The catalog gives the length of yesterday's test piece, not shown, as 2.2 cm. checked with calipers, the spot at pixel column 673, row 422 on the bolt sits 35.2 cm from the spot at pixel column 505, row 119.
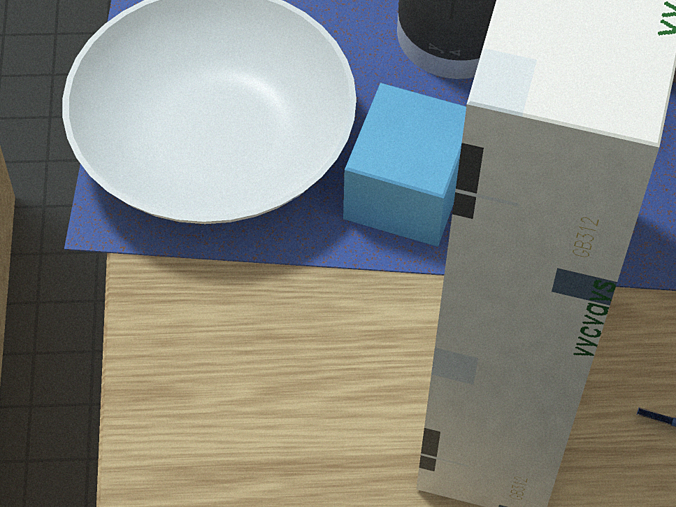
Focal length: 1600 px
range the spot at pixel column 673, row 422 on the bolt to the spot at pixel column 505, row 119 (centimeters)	35.2
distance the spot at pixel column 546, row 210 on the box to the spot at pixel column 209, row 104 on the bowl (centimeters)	40.6
